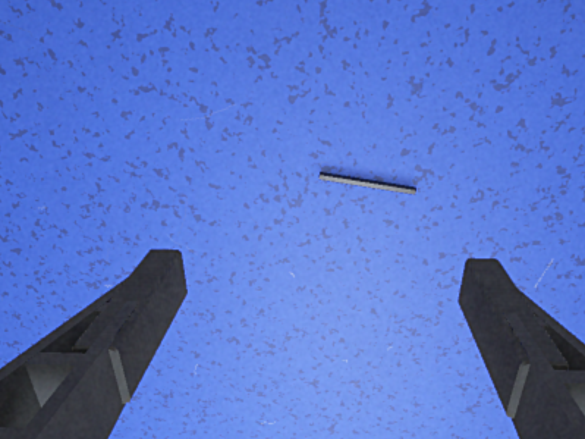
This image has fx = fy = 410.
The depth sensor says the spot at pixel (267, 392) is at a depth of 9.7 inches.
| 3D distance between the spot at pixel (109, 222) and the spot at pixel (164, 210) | 1.2 inches |
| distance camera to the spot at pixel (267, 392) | 9.7 inches |
